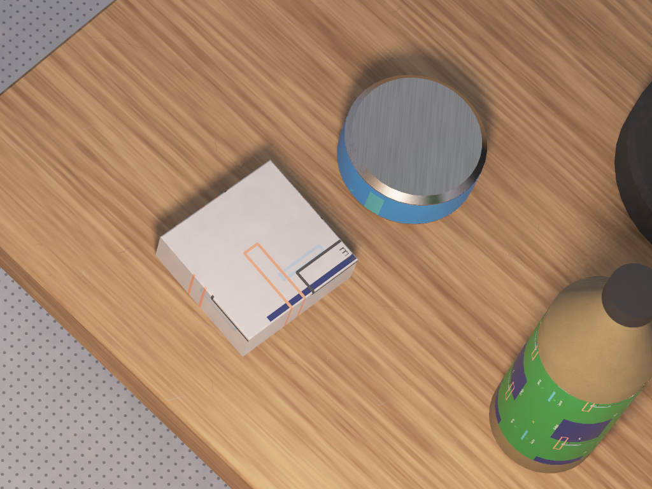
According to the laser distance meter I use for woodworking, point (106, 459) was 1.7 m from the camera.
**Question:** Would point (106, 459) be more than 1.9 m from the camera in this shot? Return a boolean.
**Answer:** false

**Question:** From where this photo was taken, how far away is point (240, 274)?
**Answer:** 1.1 m

